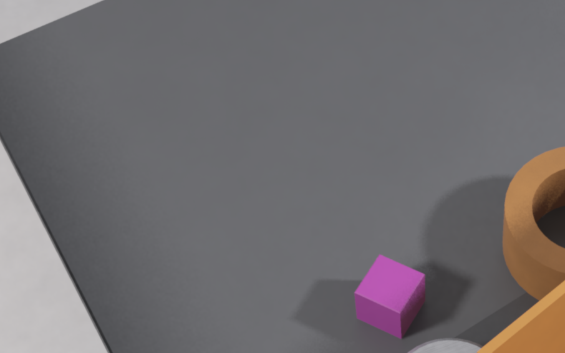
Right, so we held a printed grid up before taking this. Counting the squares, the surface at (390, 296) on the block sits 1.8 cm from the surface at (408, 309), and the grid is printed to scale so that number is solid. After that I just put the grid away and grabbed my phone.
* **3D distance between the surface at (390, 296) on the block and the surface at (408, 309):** 1.8 cm.
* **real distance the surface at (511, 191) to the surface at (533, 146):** 9.3 cm.
